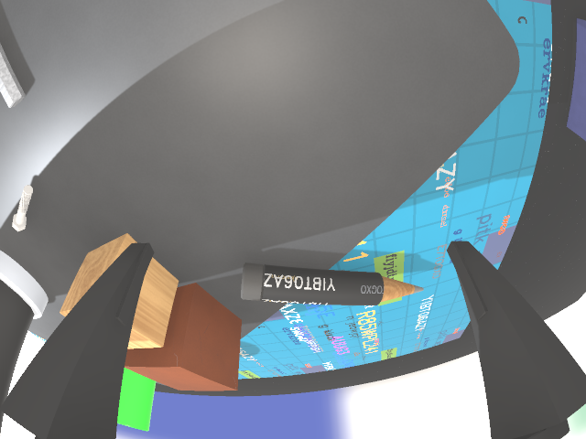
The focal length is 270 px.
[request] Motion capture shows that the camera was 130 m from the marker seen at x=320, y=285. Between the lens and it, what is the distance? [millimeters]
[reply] About 126 mm, going by the photo. Is 130 m a typo?
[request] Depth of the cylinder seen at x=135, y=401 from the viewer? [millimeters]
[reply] I'd estimate 181 mm.
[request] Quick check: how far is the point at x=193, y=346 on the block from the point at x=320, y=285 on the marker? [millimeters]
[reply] approx 73 mm
